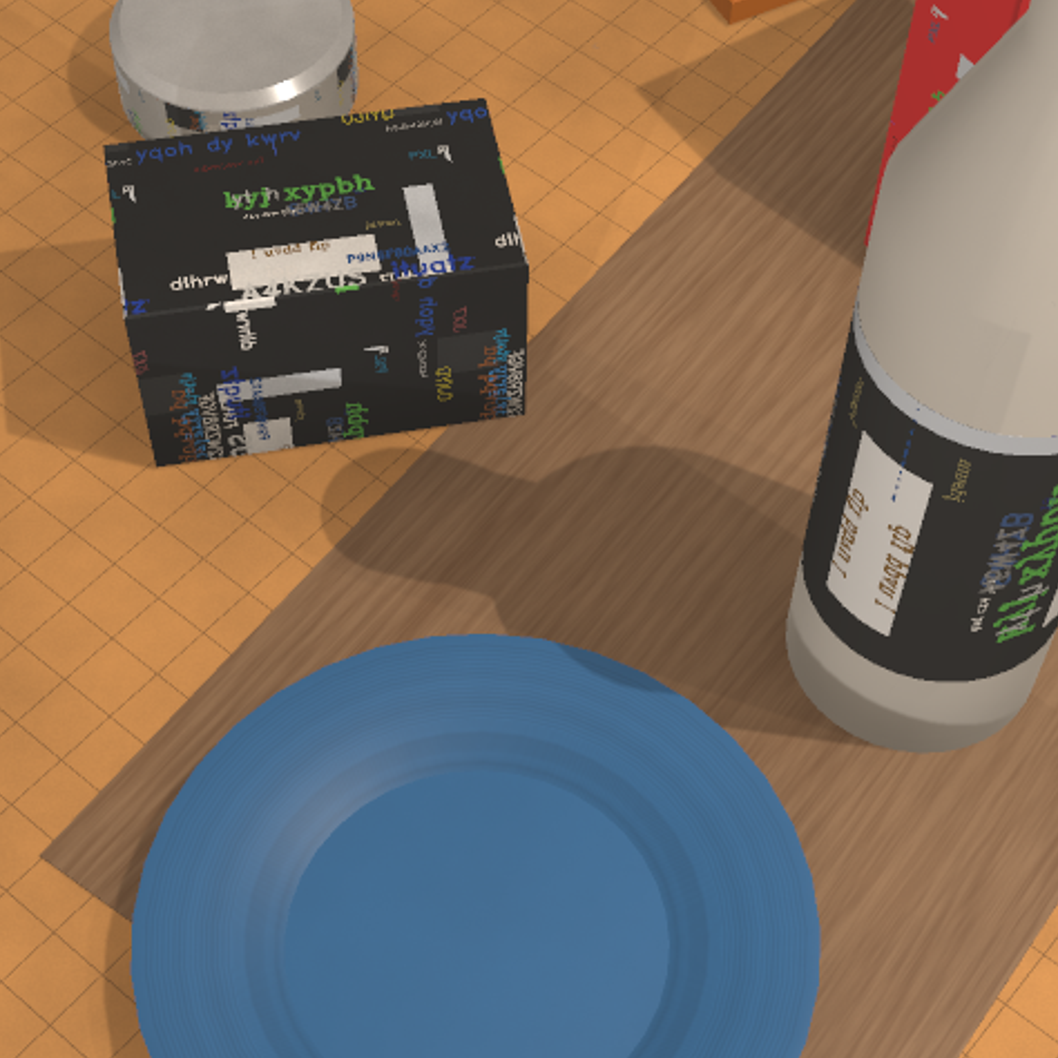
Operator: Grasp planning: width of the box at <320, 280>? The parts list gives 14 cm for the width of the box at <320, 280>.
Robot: 14 cm
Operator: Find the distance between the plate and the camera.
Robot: 68.7 cm
